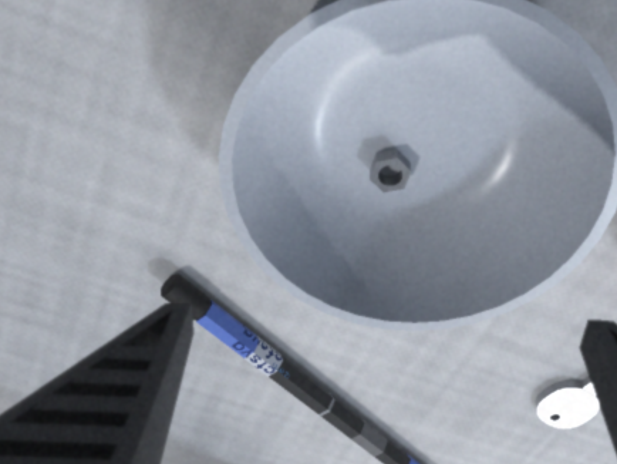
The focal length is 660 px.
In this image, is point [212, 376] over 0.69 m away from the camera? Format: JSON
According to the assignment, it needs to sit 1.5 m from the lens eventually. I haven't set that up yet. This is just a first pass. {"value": false}
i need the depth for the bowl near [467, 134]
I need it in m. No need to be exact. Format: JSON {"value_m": 0.17}
